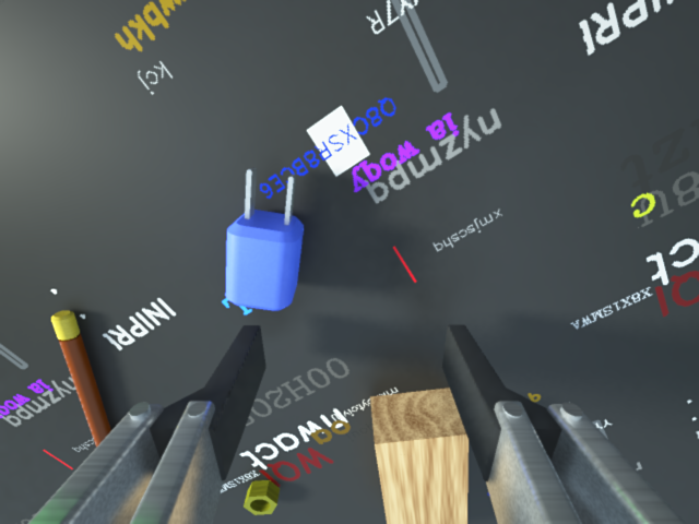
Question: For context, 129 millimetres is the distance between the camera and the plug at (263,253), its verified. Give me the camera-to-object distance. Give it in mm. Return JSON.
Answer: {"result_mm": 129}

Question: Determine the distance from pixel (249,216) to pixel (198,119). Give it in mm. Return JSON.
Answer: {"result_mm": 47}

